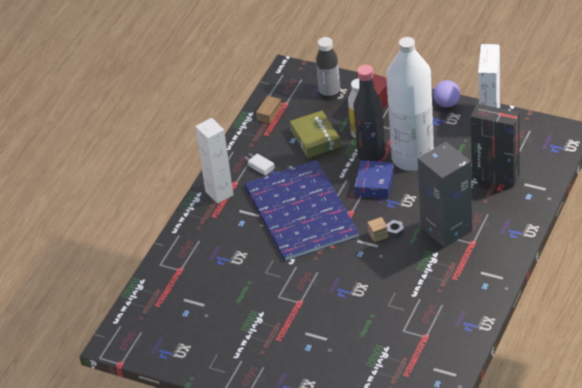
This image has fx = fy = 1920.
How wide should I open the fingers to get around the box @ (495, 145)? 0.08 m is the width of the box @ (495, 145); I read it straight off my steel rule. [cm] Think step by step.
True size = 8.0 cm (as stated)
No estimate is needed, so the answer is 8.0 cm.
